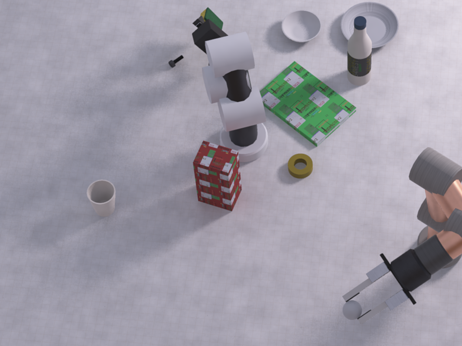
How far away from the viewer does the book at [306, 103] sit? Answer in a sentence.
The camera is 4.17 m from the book at [306, 103].

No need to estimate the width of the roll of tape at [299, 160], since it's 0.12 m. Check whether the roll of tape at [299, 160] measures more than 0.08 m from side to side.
Yes.

